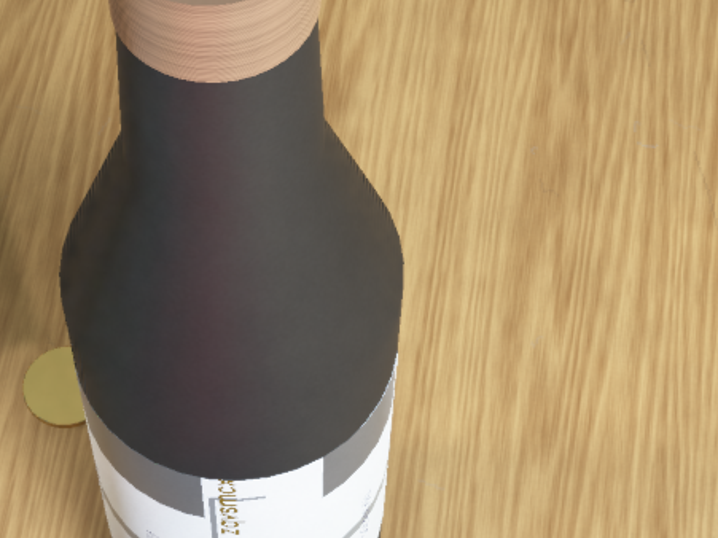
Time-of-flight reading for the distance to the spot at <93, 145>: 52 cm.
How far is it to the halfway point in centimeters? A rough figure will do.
Going by the figure you gave, it's 26 cm.

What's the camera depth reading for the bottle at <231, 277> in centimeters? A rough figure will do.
The camera is 31 cm from the bottle at <231, 277>.

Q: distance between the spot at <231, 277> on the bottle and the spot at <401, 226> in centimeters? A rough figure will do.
It comes to 21 cm.

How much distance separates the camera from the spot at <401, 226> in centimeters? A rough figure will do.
The depth is 51 cm.

